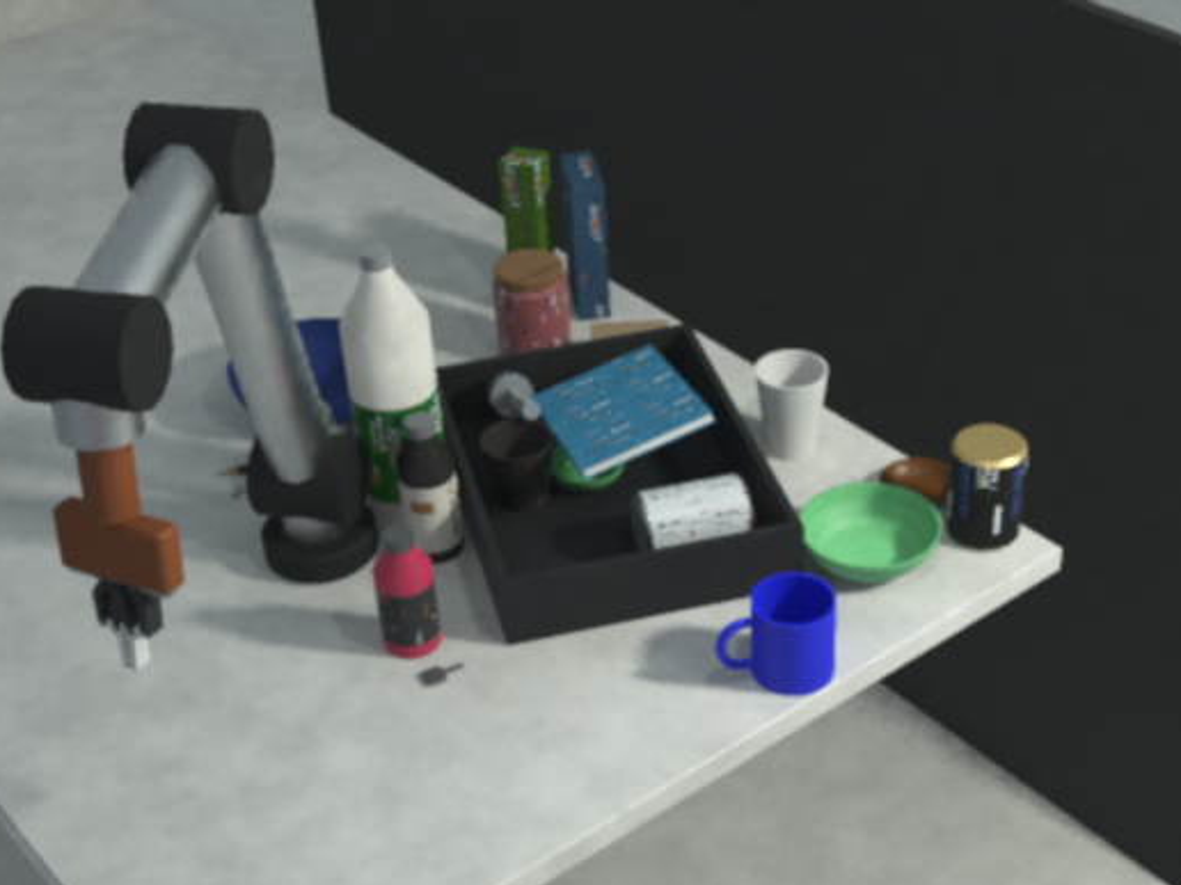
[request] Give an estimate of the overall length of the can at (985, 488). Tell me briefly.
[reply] The true length of the can at (985, 488), not its pixel size, is 0.12 m.
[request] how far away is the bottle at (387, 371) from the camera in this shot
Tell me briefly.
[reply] The depth of the bottle at (387, 371) is 1.93 m.
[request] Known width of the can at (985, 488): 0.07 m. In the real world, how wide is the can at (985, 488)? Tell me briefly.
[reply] The can at (985, 488) measures 0.07 m across.
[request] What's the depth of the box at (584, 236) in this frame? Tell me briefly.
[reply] The range from the camera to the box at (584, 236) is 2.34 m.
